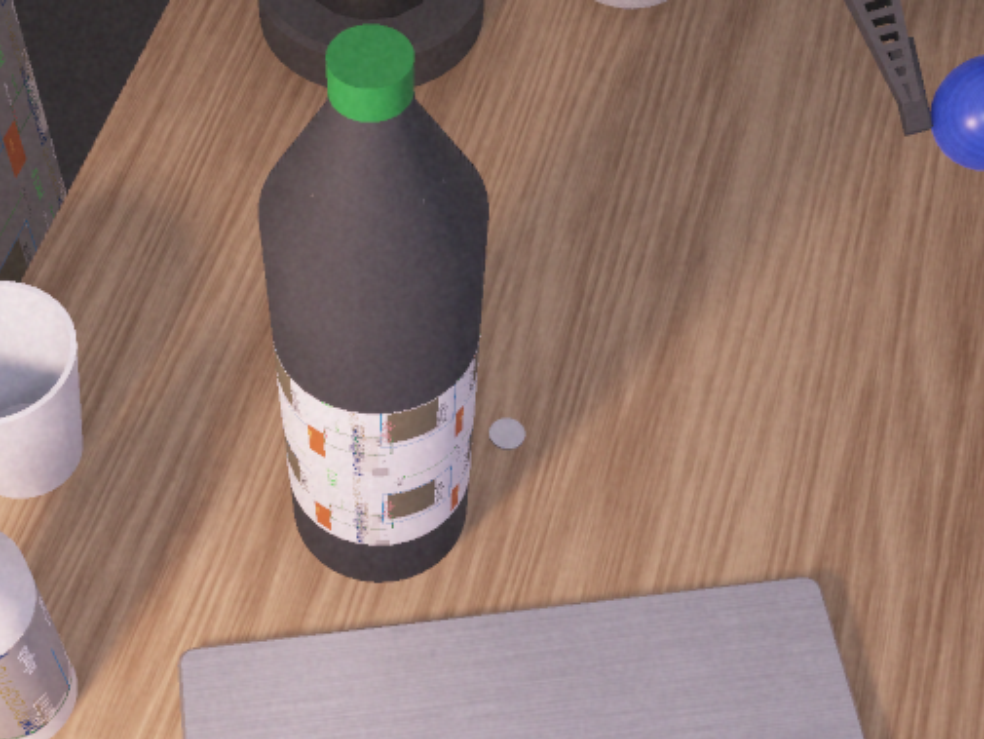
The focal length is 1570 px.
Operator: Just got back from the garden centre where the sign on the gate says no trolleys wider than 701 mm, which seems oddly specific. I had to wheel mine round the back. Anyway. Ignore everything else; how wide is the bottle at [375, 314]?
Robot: 83 mm
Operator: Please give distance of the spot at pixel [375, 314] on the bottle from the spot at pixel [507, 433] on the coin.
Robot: 246 mm
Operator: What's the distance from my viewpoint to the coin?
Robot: 818 mm
